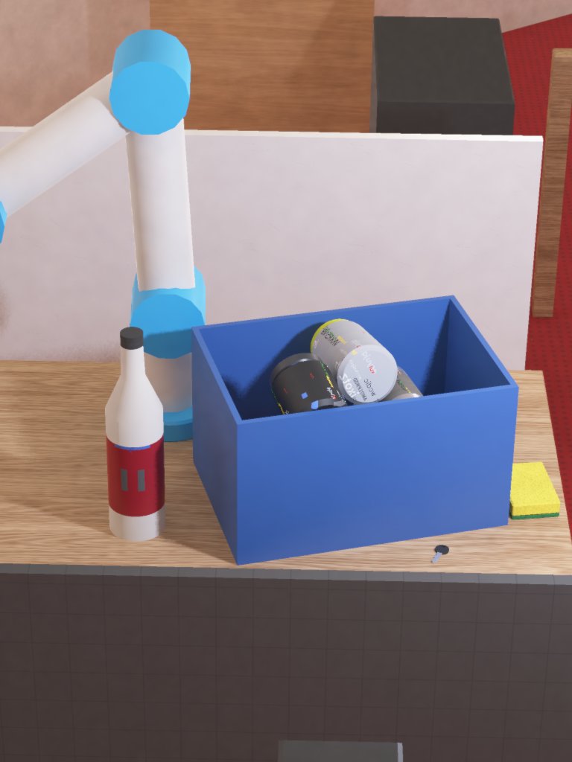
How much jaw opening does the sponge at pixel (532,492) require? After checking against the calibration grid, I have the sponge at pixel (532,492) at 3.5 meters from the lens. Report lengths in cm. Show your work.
Distance ≈ 350.0 cm (as stated)
Edges: (511, 491), (554, 489)
Size in pixels = √((554 − 511)² + (491 − 489)²) = 43 px
Focal length ≈ 2080 px
Actual size = distance × size in pixels ÷ focal length = 350.0 × 43 ÷ 2080 = 7.2 cm
